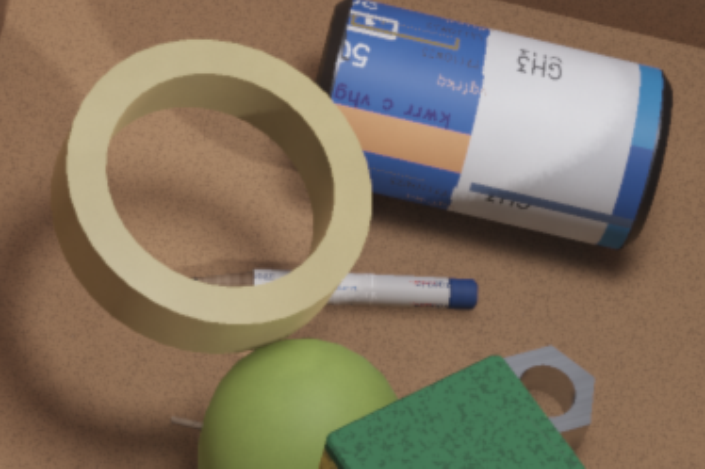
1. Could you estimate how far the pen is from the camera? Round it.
around 98cm
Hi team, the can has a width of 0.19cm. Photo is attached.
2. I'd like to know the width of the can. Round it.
I think there's been a mix-up: it looks like 6cm, not 0.19cm.
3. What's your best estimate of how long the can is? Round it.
around 12cm
